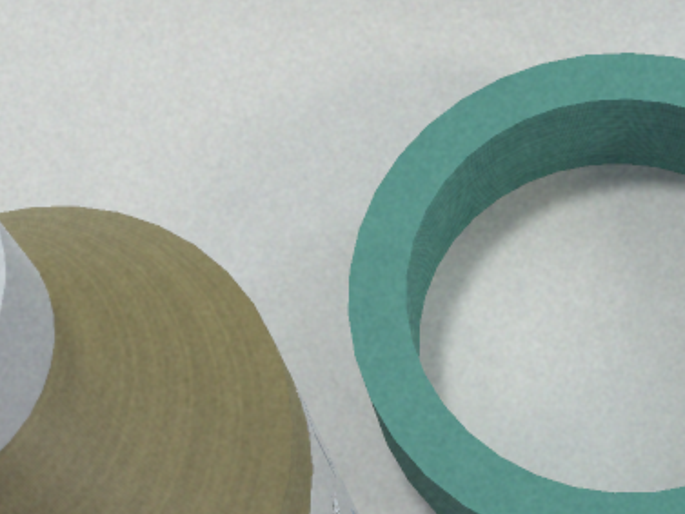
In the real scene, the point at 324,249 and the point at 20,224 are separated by 12.5 cm, point to point.
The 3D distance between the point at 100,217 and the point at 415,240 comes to 9.2 cm.
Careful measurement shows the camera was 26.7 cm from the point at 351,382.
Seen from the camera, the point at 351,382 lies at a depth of 26.7 cm.
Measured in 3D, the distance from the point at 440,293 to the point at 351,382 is 2.5 cm.
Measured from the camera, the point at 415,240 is 25.3 cm away.
